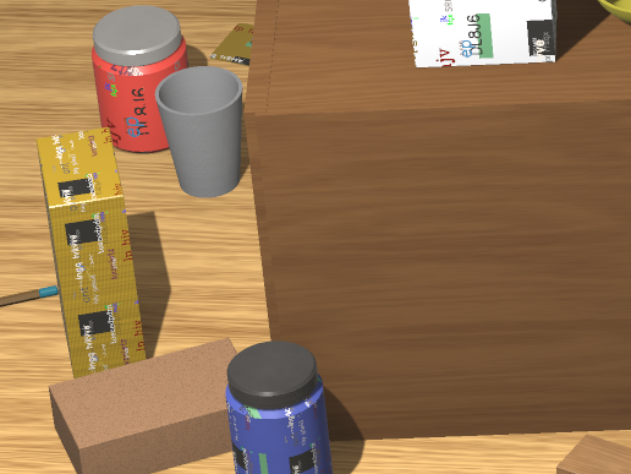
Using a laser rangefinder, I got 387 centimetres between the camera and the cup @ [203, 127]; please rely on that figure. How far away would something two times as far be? 774 centimetres
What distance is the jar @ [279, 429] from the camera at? 353 centimetres
